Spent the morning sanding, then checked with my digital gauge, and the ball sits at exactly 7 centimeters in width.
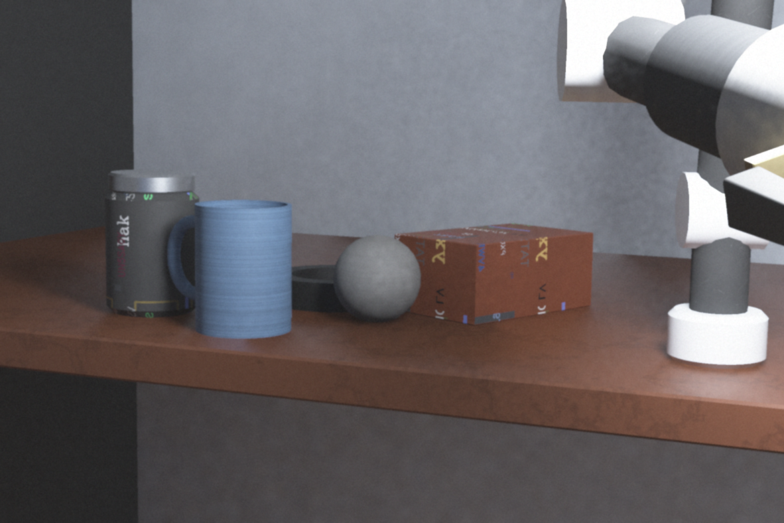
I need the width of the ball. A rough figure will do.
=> It's 7 centimeters, as stated.
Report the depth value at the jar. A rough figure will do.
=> Depth: 106 centimeters.
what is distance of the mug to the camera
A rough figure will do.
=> That's 99 centimeters.
